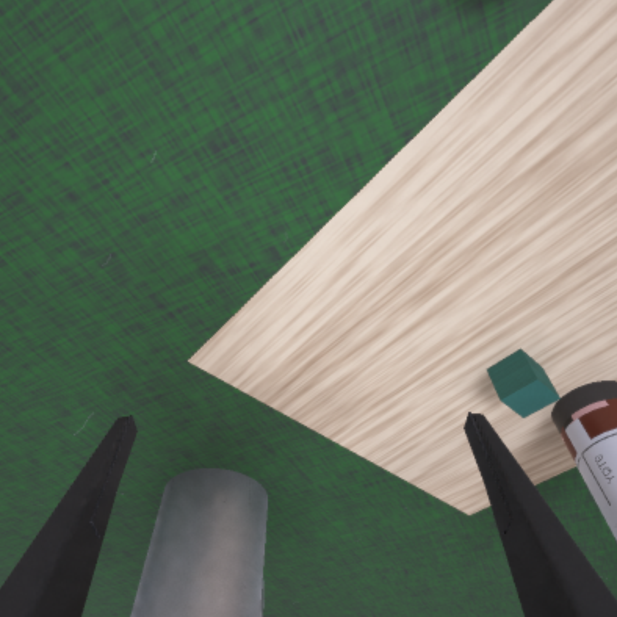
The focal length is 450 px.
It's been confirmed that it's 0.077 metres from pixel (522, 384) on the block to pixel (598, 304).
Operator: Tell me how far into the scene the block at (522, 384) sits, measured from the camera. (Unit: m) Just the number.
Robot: 0.329
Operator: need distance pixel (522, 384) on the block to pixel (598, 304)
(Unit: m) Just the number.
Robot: 0.077
